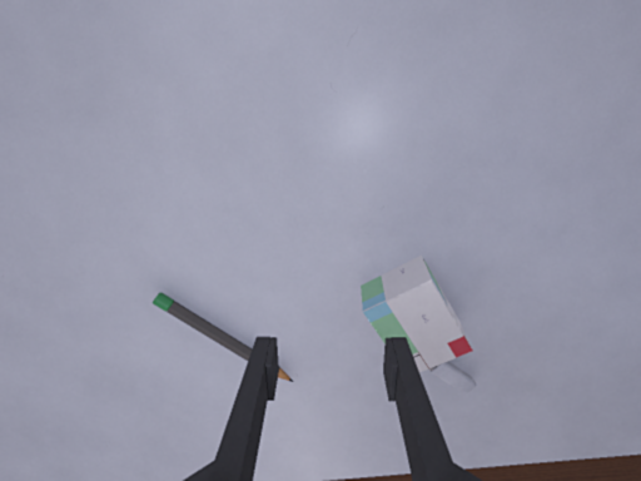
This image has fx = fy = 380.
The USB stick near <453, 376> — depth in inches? 11.2 in.
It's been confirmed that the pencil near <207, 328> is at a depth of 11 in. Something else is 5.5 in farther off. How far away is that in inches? 16.5 in.
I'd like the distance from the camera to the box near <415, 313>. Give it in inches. 9.2 in.
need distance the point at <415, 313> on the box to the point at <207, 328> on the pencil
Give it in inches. 6 in.
